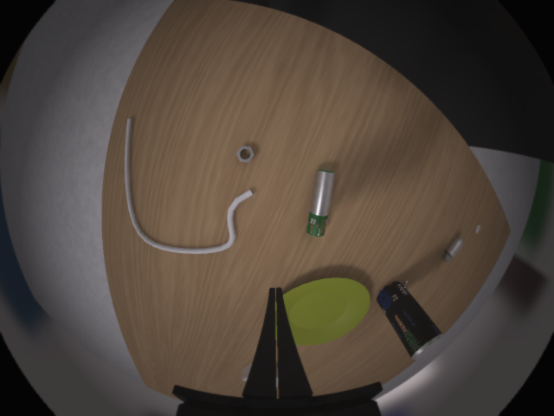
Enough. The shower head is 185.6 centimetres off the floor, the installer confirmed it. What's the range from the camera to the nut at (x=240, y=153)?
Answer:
18.3 centimetres
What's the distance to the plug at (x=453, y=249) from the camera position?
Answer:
23 centimetres
